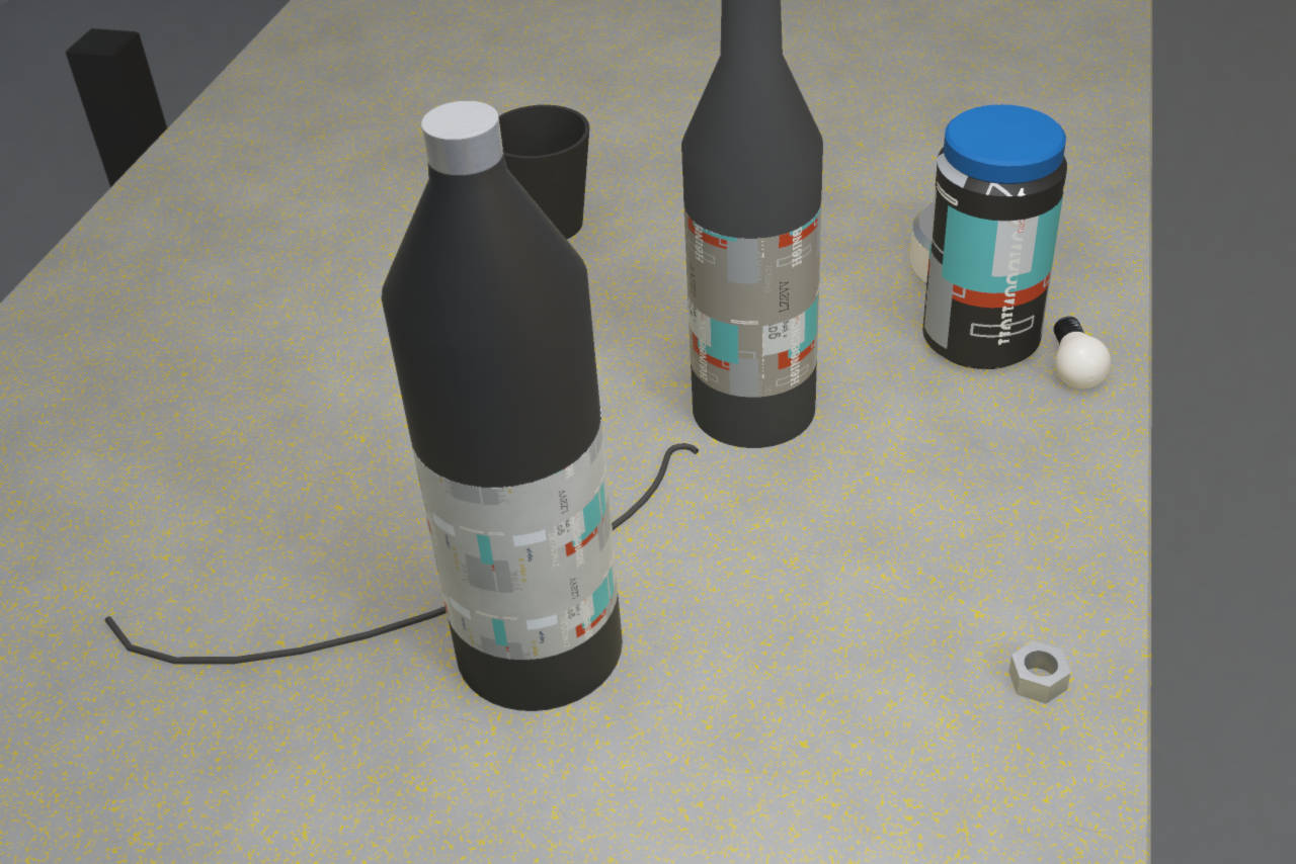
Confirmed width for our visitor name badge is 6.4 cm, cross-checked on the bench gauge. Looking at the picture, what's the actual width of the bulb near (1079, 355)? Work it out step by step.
Depth: about 90.3 cm
Edge pixels: (1058, 372), (1093, 337)
Span in pixels = sqrt((1093 - 1058)^2 + (372 - 337)^2) = 49 px
Focal length: about 1490 px
True span = depth * span in pixels / focal length = 90.3 * 49 / 1490 = 3.0 cm
